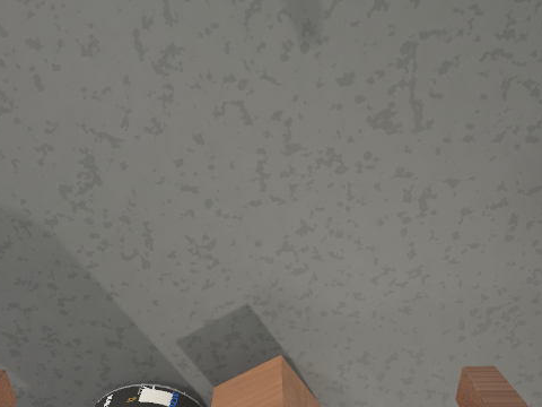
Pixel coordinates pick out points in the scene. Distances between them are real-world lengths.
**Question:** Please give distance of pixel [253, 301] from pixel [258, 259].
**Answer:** About 1 inch.

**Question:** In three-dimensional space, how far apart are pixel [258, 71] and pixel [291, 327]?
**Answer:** About 5 inches.

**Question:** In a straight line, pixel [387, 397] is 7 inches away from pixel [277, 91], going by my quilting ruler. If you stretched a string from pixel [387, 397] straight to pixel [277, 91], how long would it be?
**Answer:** 7 inches.

